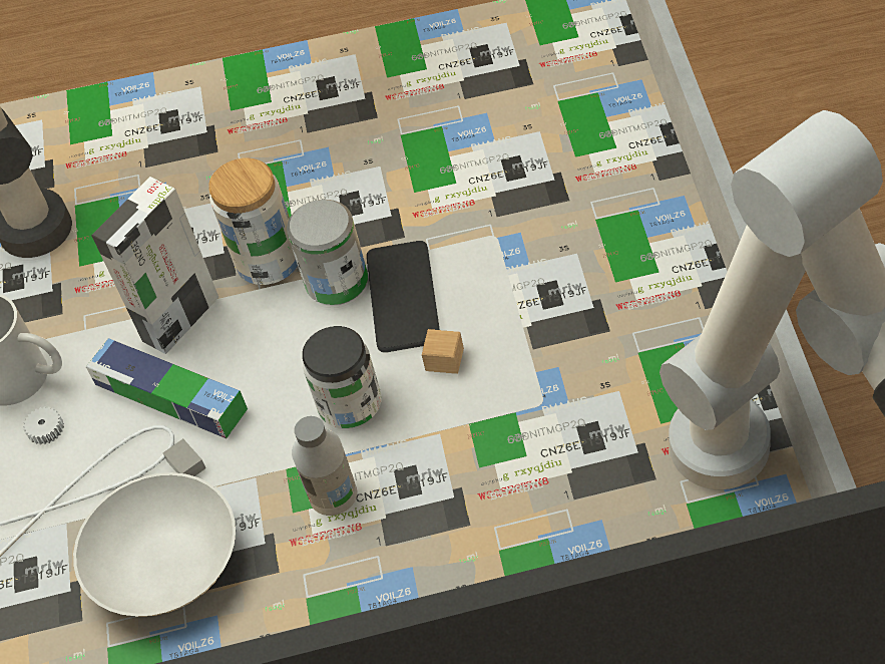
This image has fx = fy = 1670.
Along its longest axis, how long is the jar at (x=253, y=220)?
0.15 metres
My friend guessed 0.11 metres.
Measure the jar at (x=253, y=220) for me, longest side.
0.15 metres
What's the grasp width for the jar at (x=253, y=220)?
0.08 metres
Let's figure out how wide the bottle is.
0.05 metres
